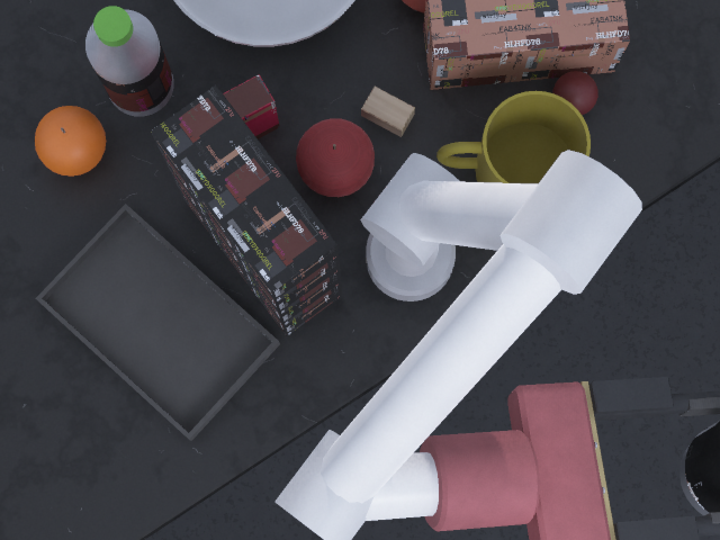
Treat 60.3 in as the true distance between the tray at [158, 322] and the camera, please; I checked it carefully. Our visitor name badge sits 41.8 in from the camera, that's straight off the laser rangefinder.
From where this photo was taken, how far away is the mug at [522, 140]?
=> The camera is 61.6 in from the mug at [522, 140].
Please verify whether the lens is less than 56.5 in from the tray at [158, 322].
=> No
